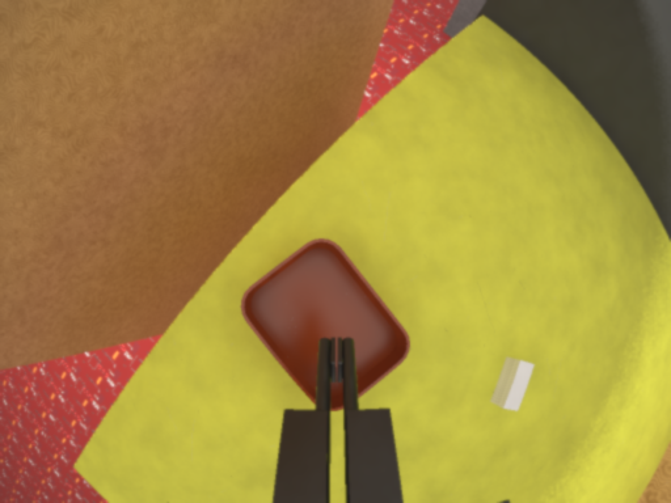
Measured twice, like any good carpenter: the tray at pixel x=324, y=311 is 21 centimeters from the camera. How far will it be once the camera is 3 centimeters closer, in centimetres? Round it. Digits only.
18
